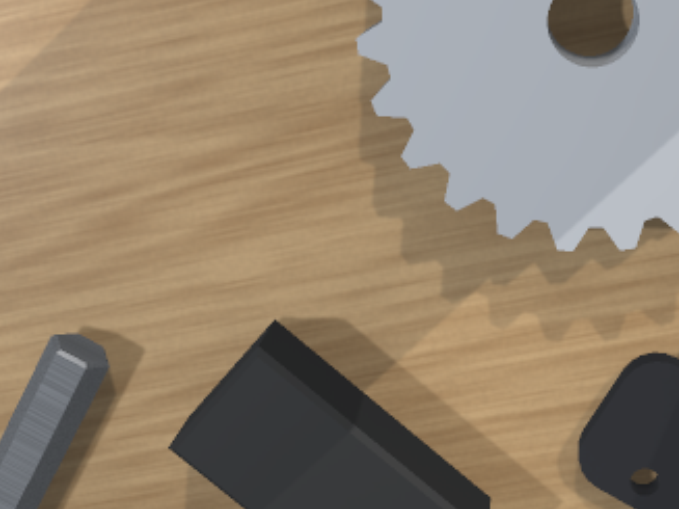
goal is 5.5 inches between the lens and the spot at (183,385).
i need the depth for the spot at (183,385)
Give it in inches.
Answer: 7.1 inches
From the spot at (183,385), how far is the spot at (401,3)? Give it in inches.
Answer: 2.5 inches
